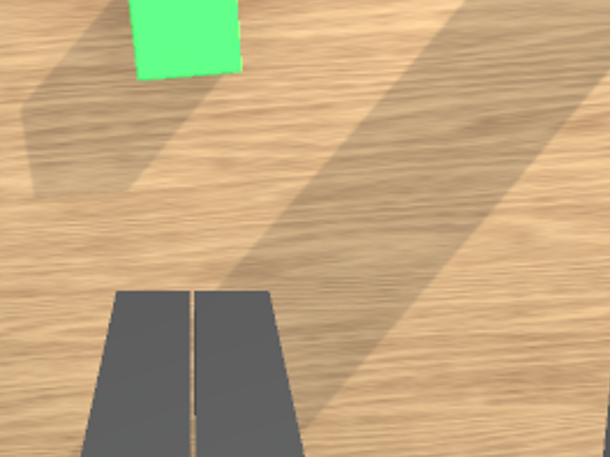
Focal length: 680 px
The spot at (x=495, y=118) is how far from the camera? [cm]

46.1 cm

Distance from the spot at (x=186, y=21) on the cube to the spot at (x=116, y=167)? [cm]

12.5 cm

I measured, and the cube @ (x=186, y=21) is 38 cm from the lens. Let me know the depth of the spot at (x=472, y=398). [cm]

58.2 cm

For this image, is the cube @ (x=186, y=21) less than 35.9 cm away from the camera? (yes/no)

no

